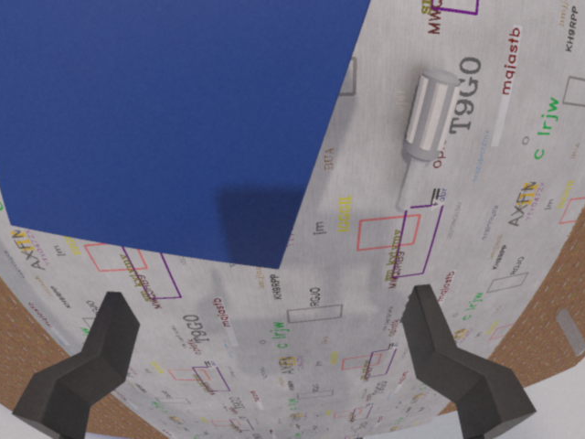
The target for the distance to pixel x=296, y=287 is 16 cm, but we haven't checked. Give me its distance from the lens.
Approx. 29.9 cm
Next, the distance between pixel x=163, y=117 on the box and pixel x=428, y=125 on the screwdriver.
Approx. 14.8 cm
